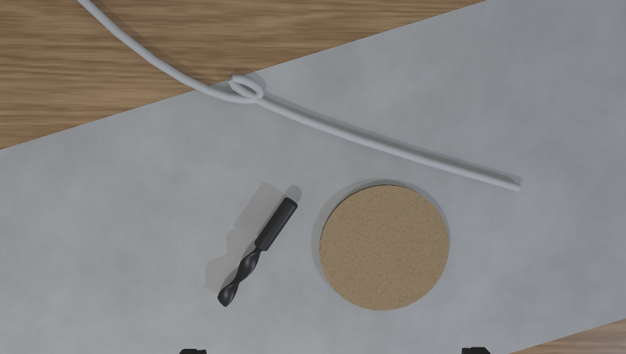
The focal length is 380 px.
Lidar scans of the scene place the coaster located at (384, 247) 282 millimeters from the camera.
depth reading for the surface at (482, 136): 277 millimeters.
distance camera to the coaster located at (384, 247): 282 millimeters.
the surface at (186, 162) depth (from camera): 271 millimeters.
